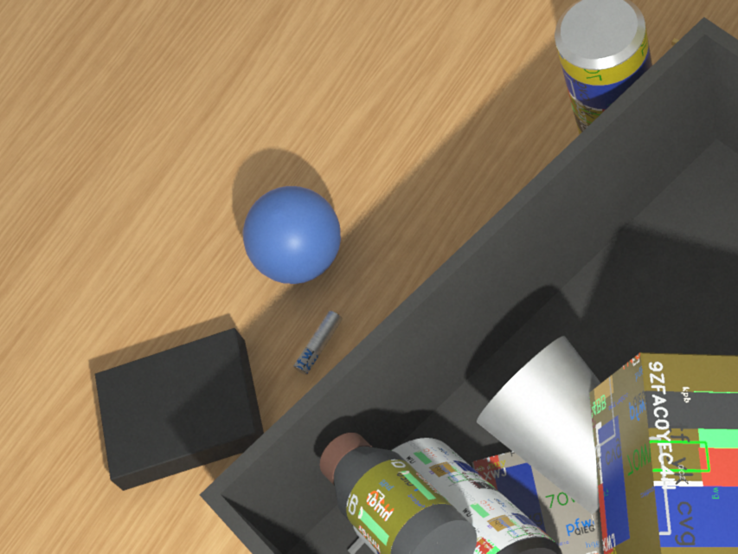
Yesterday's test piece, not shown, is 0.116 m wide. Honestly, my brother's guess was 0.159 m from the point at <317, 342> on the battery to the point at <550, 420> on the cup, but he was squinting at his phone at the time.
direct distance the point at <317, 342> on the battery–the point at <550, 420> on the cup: 0.203 m.
